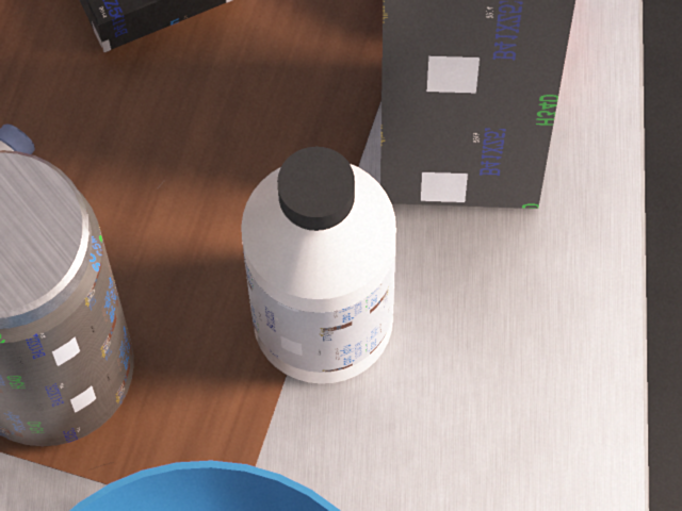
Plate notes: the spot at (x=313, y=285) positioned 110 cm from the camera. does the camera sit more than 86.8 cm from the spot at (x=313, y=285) yes
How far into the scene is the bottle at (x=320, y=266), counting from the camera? 109.3 cm
